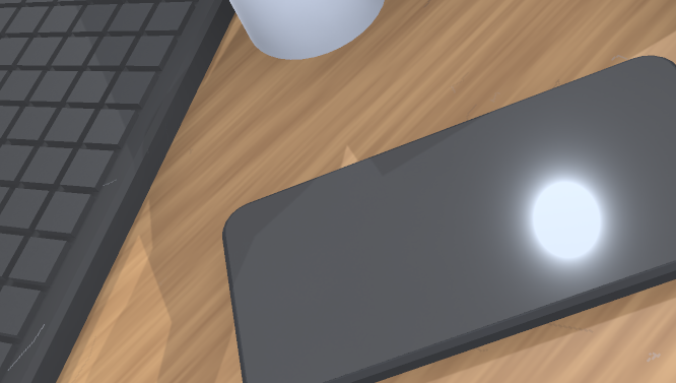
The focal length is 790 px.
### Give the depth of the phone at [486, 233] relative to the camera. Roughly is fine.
23 cm

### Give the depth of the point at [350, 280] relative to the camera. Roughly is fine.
23 cm

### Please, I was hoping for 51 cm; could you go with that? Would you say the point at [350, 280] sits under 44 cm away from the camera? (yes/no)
yes

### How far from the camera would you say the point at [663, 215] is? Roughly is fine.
21 cm

